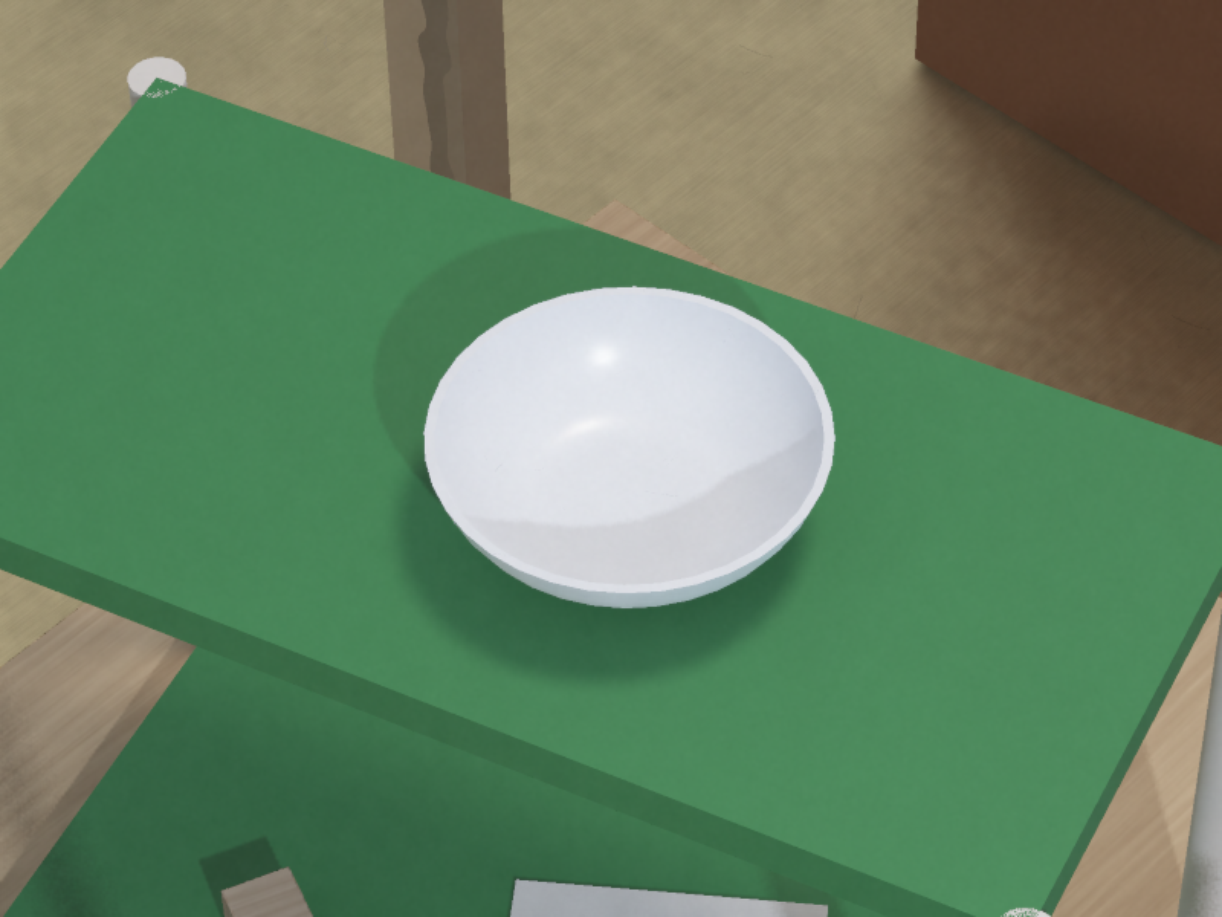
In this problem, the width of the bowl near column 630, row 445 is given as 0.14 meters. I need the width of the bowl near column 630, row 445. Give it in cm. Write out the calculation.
Real size = 14.0 cm (your figure)
No estimate is needed, so the answer is 14.0 cm.
